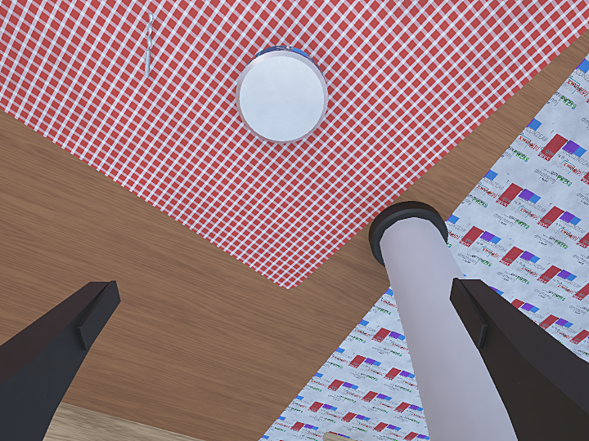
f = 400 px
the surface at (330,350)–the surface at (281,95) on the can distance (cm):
39
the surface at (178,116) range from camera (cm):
41
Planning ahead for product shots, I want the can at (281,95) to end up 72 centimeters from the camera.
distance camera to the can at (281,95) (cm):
36
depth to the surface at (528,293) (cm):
142
